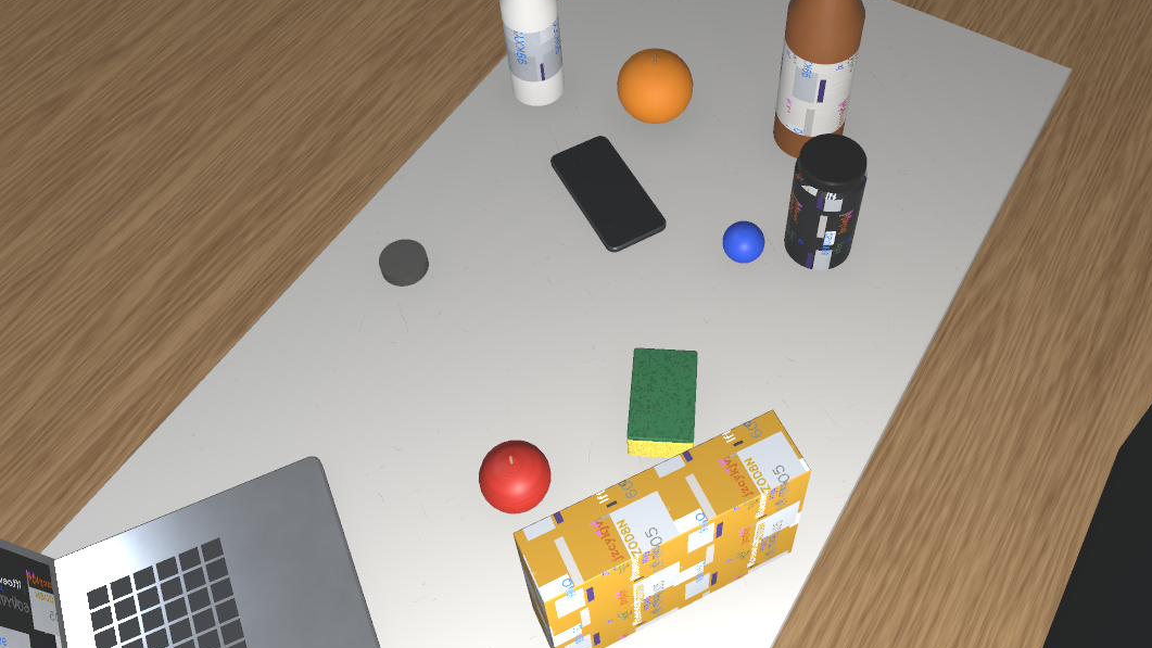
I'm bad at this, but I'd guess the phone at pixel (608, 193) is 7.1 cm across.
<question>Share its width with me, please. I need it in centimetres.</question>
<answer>6.9 cm</answer>
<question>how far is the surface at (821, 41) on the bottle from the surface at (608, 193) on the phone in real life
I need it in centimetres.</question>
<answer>27.7 cm</answer>
